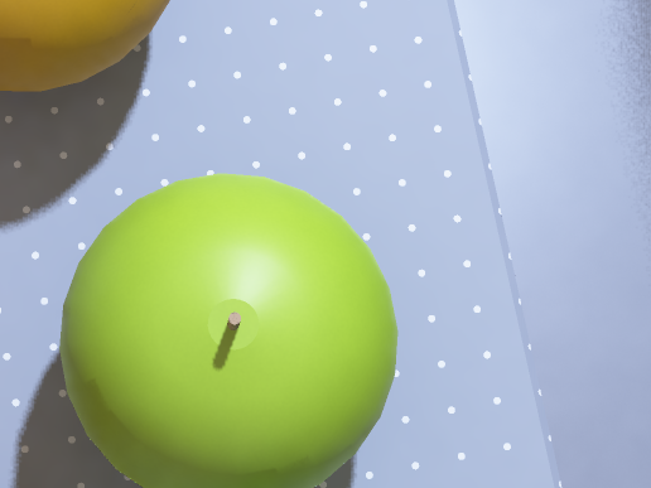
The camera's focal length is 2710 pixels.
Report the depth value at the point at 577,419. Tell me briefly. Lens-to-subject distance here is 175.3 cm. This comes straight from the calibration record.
Depth: 175.3 cm.

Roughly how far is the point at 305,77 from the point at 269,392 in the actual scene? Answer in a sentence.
I get 12.3 cm.

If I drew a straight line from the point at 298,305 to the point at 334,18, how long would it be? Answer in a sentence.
It comes to 12.1 cm.

